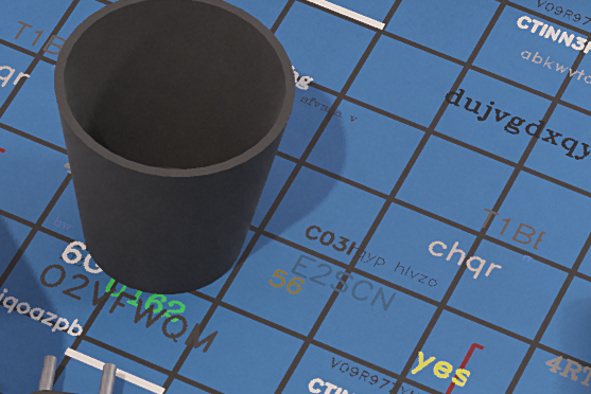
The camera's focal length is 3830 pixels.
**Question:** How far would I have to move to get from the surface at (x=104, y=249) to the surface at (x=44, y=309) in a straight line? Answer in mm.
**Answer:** 28 mm

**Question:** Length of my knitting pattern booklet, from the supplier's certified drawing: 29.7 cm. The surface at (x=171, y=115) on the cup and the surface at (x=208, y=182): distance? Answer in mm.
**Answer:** 77 mm

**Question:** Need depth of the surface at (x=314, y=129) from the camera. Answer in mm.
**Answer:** 1293 mm

